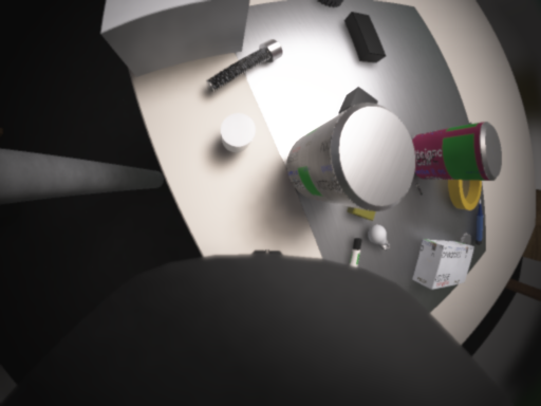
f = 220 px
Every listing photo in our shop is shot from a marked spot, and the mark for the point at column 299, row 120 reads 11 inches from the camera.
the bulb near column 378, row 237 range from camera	11 inches.
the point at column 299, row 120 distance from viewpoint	11 inches.
